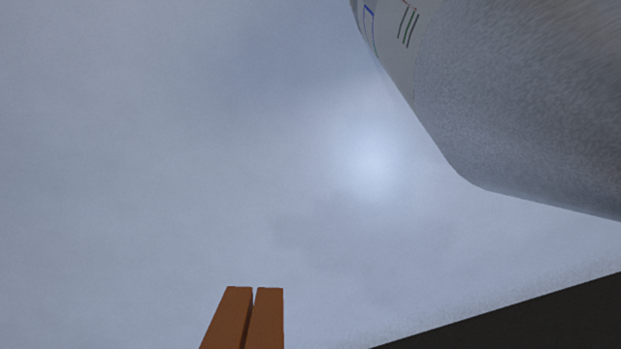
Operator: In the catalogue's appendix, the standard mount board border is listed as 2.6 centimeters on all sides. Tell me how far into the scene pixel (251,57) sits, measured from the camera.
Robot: Estimated at 21.5 centimeters.
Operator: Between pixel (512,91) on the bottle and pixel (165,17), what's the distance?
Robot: About 18.1 centimeters apart.
